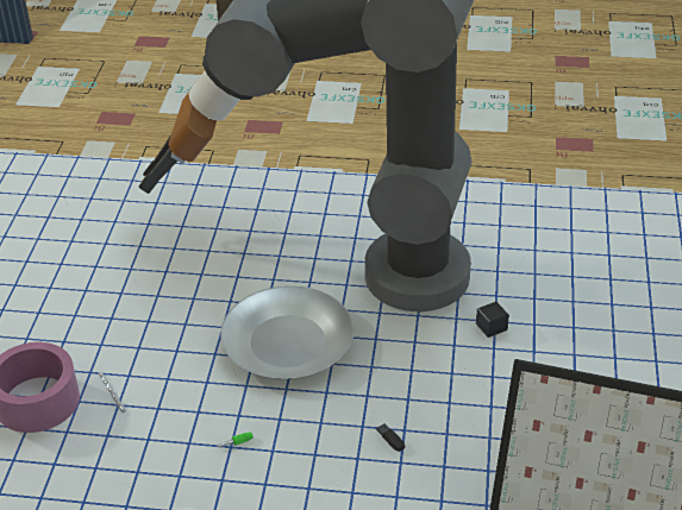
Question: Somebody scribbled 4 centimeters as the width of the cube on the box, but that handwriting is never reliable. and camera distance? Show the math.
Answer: True size: about 3.8 cm
Edge pixels: (478, 324), (507, 313)
Apparent size = sqrt((507 - 478)^2 + (324 - 313)^2) = 31 px
Focal length: about 1210 px
Distance from the camera = focal length * true size / apparent size = 1210 * 3.8 / 31 = 148.3 cm
